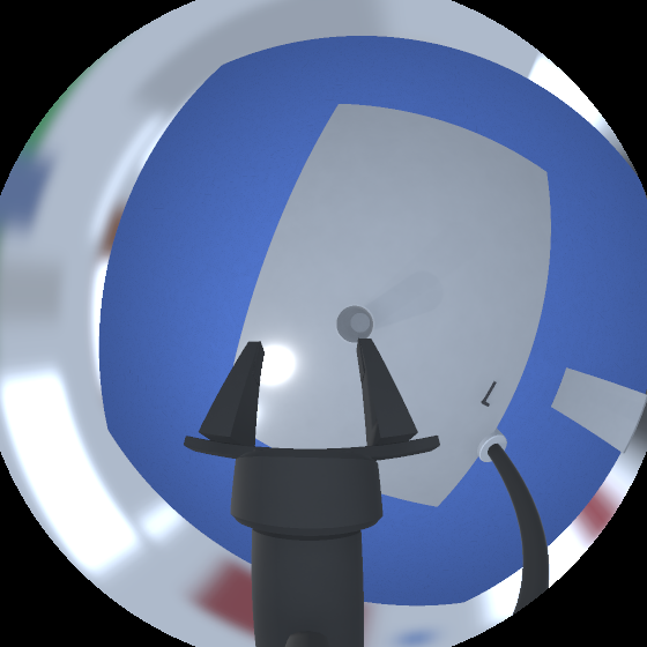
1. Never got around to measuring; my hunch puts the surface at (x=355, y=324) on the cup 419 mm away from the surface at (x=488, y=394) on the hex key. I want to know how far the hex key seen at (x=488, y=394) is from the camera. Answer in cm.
40
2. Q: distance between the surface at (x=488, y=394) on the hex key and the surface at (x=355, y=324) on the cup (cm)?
38.1
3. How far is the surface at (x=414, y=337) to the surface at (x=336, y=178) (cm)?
45.4
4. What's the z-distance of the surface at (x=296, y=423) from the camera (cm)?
53.8
